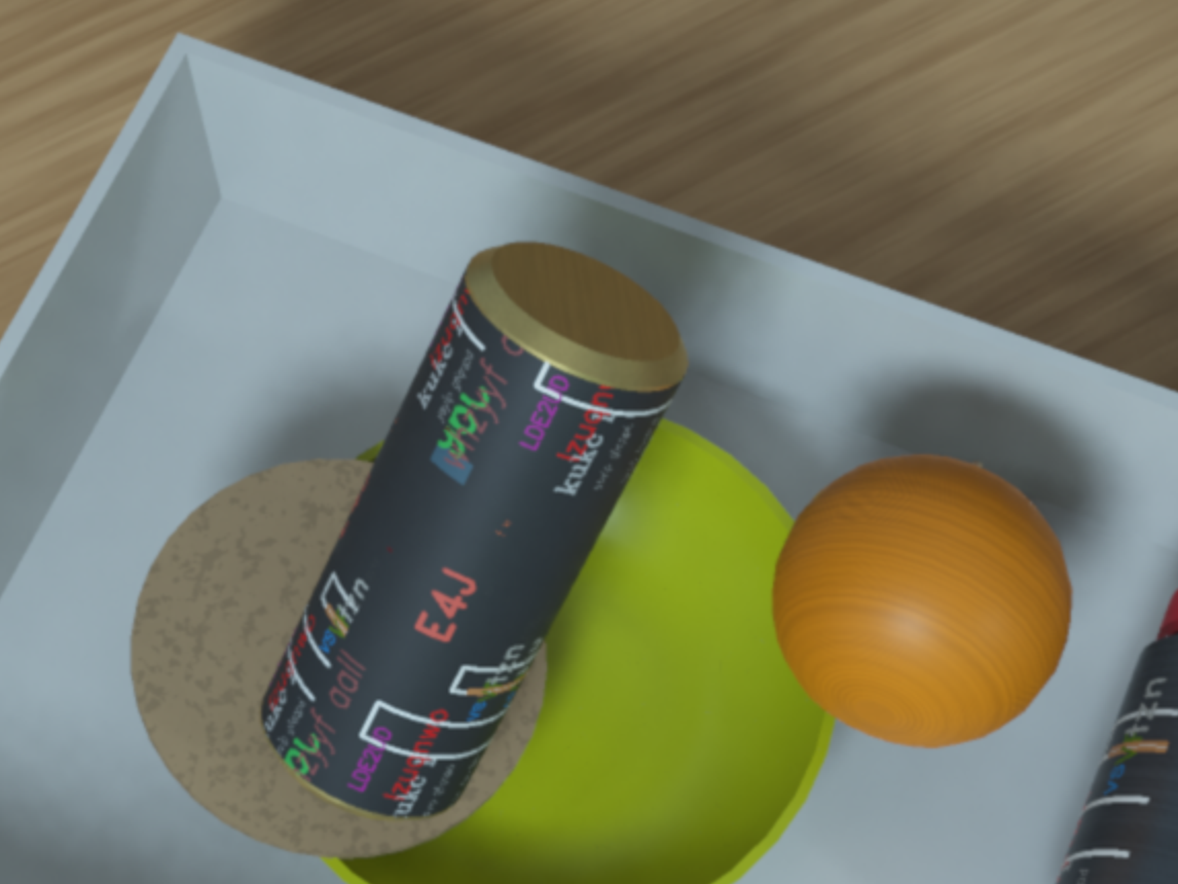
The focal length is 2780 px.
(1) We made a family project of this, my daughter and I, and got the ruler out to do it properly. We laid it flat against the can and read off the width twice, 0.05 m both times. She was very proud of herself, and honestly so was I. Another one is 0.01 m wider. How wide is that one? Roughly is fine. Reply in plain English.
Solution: That would be 0.06 m.
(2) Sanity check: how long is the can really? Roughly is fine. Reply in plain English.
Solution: Along its longest axis, the can measures 0.14 m.
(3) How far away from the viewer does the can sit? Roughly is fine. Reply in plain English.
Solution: Measured from the camera, the can is 0.58 m away.
